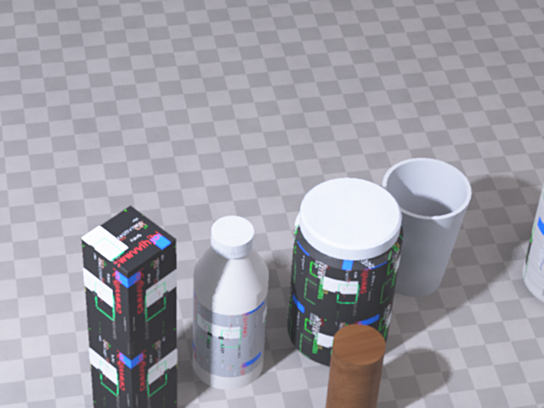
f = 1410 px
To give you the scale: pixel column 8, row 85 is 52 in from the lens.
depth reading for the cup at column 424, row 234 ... 42.9 in
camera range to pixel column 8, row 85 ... 52 in
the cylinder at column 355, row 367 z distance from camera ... 39.3 in
